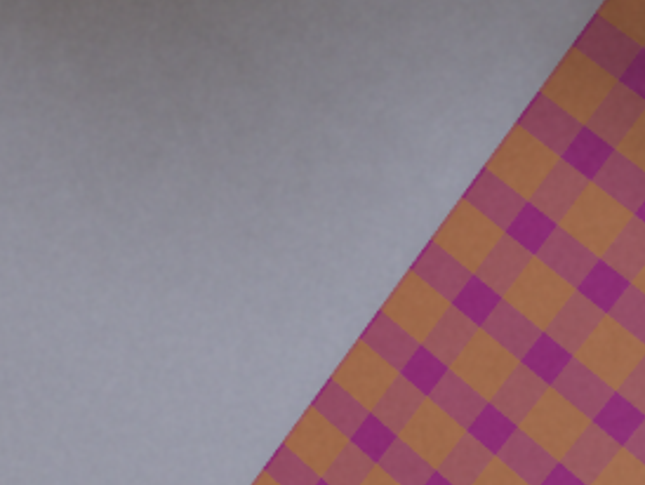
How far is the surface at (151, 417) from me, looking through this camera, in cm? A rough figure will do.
25 cm
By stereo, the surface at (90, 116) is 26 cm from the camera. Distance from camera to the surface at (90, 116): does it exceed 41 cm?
No
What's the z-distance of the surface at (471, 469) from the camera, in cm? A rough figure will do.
22 cm
